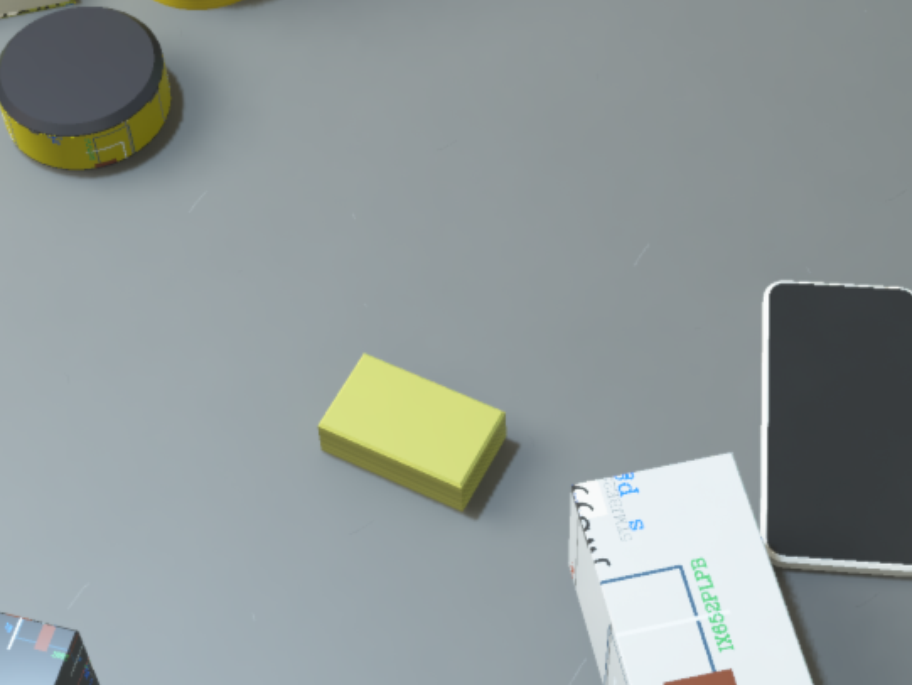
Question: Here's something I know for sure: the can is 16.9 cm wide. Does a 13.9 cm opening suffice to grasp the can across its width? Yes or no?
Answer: No

